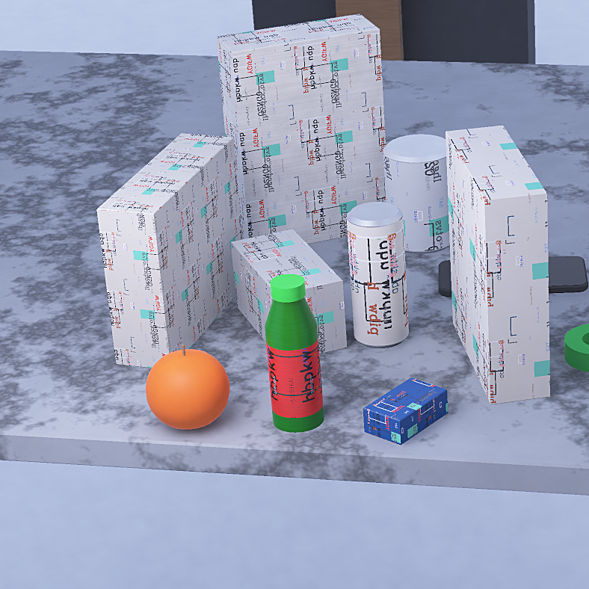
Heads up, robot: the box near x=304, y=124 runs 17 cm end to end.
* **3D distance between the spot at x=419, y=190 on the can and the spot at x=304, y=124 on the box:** 10 cm
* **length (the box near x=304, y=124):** 17 cm
